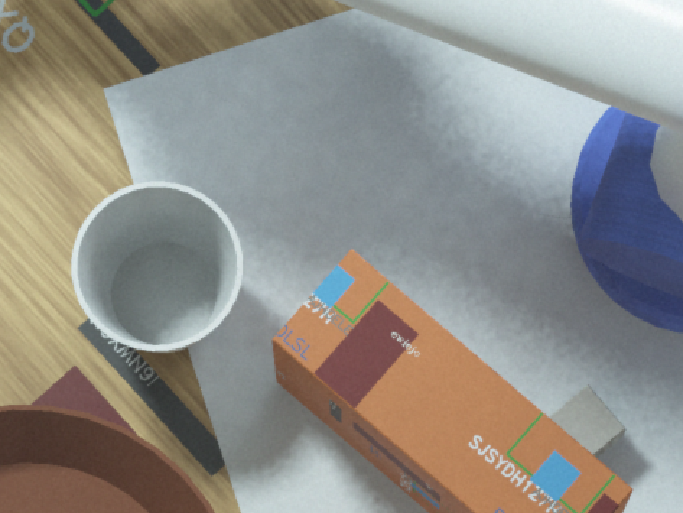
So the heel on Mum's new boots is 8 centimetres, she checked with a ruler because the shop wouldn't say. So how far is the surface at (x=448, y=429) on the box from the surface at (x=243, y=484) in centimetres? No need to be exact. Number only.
20
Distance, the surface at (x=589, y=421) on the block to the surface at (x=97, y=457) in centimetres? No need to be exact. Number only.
27
